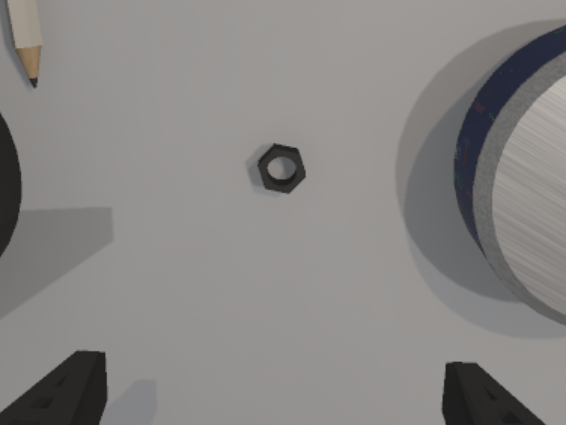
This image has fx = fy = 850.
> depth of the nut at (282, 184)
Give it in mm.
255 millimeters
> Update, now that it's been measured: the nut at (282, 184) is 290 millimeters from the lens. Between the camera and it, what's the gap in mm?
290 millimeters
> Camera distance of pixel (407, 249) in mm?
304 millimeters
